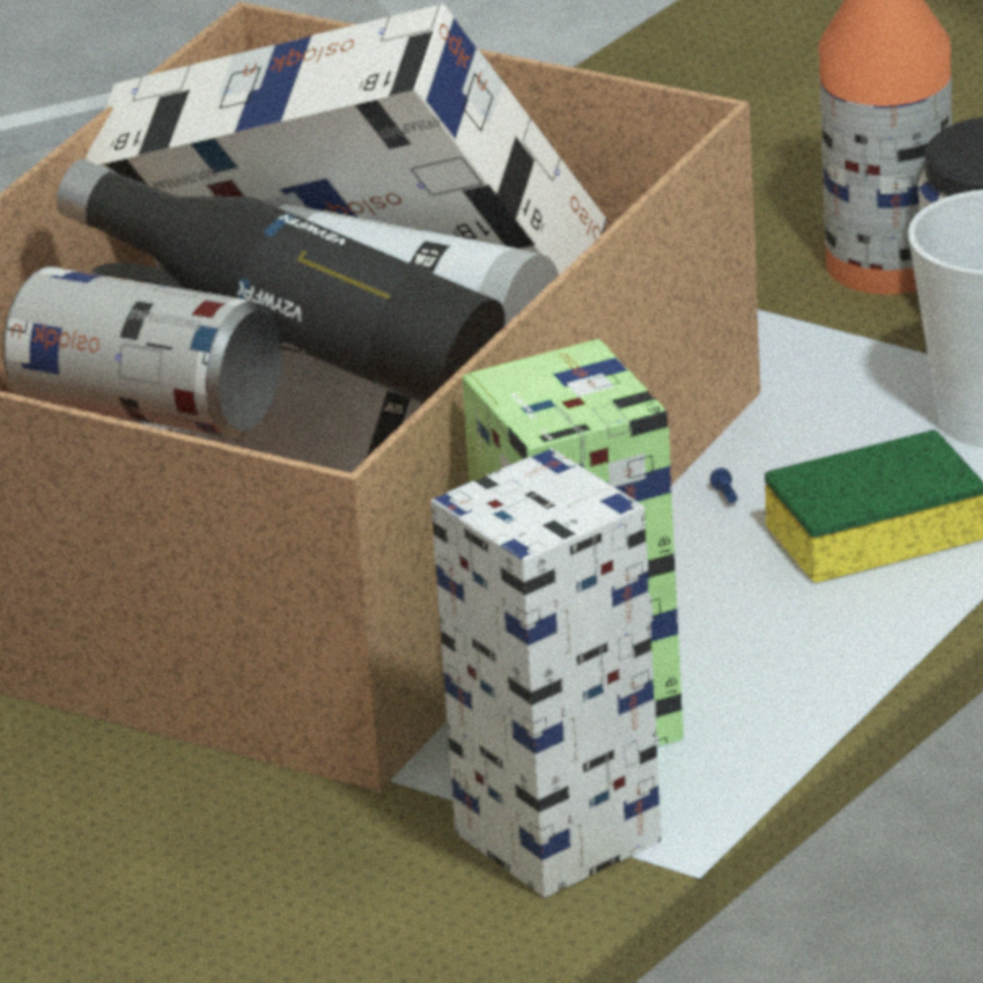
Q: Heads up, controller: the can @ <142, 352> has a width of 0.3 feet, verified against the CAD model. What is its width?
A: 0.3 feet
